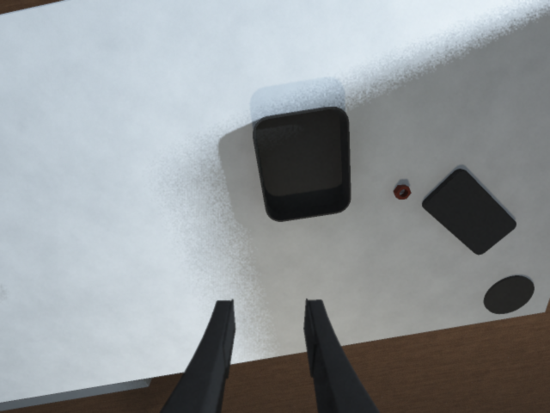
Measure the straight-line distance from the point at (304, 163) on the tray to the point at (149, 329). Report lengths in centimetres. approximately 40.6 centimetres
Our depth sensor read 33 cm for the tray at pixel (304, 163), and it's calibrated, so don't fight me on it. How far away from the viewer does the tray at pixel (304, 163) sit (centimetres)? 33 centimetres
